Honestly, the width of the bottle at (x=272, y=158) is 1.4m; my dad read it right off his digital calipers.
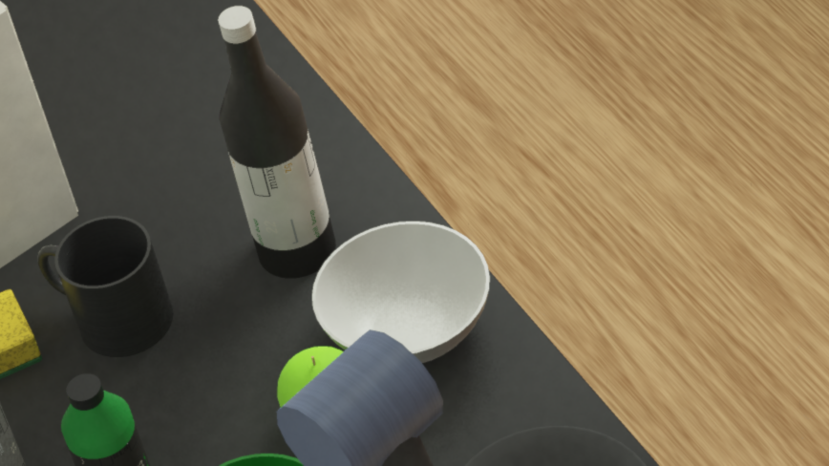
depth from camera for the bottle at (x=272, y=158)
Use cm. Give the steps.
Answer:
1.4m can't be right, so I'll go by the picture.
Real span ~ 7.5 cm
Endpoints: (228, 152), (307, 130)
Apparent span = sqrt((307 - 228)**2 + (152 - 130)**2) = 82 px
Focal length ~ 2520 px
Distance = focal length * real span / apparent span = 2520 * 7.5 / 82 = 230.5 cm
